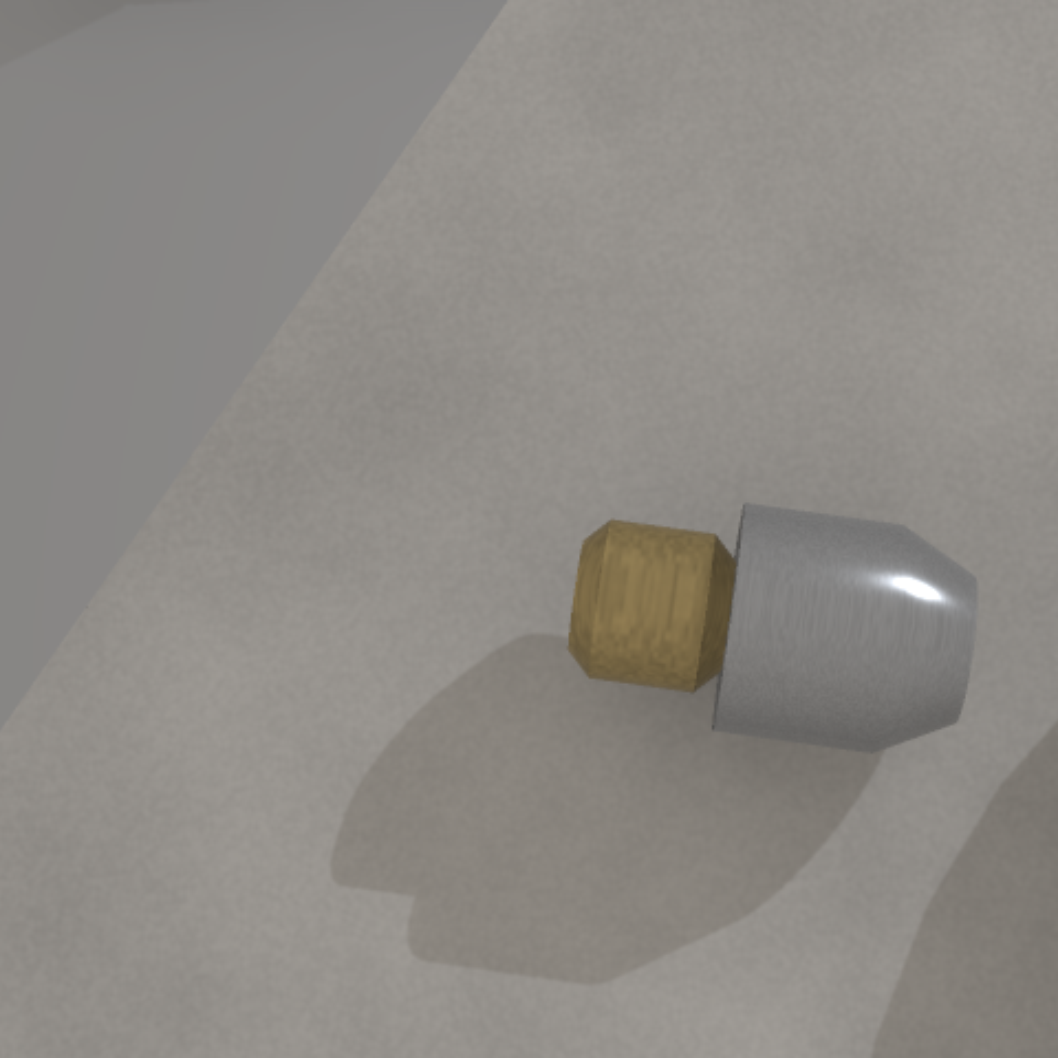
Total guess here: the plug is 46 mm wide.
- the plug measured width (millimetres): 20
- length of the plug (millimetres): 36
